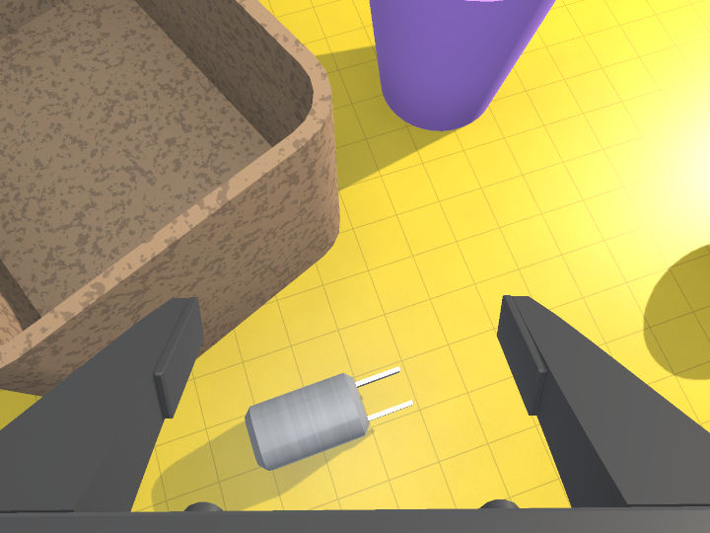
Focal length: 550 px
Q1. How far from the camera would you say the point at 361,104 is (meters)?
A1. 0.255 m

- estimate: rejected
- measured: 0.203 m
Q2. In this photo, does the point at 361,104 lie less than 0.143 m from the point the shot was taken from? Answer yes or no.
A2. No

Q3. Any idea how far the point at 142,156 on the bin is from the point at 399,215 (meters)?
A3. 0.093 m

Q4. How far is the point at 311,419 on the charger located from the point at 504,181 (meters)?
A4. 0.107 m

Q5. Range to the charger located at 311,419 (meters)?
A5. 0.146 m

